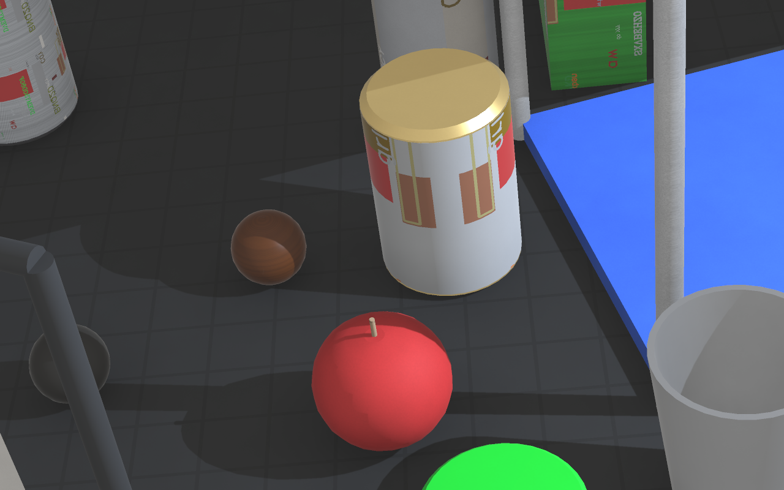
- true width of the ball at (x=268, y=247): 0.039 m.
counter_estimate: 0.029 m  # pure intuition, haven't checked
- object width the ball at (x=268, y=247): 0.039 m.
